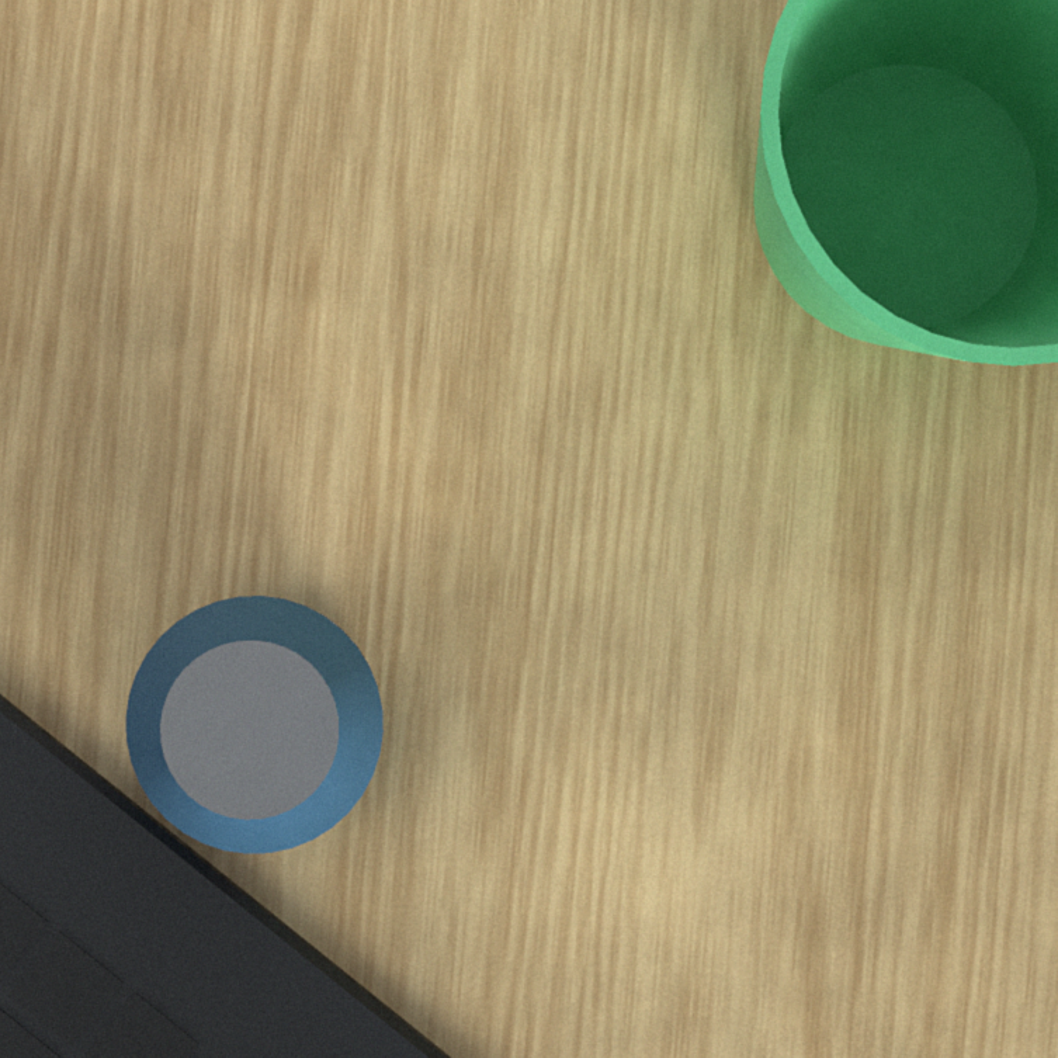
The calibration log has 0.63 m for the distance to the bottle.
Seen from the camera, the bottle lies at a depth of 0.63 m.
